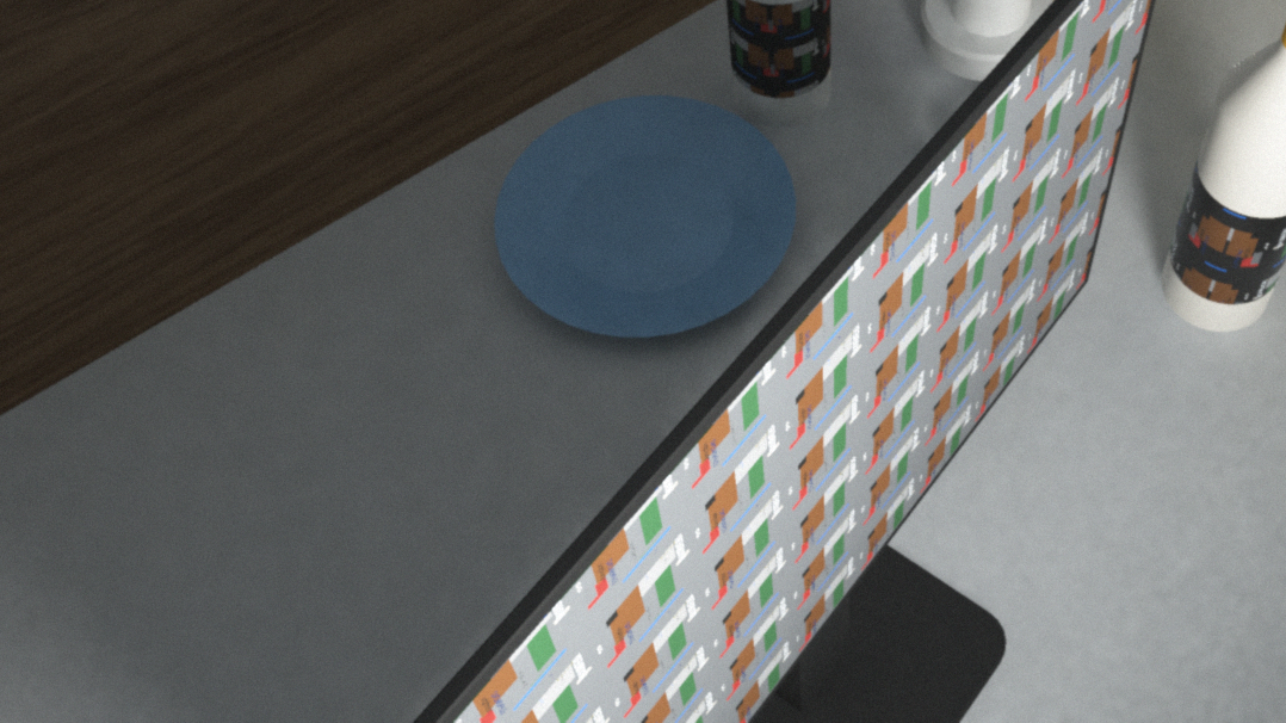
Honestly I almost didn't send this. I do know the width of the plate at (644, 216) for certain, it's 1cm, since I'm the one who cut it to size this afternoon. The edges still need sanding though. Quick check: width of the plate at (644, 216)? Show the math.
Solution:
1cm can't be right, so I'll go by the picture.
Depth ~ 129.9 cm
Endpoints: (495, 216), (795, 216)
Apparent span = 795 - 495 = 300 px
Focal length ~ 1560 px
Real span = depth * apparent span / focal length = 129.9 * 300 / 1560 = 25.0 cm
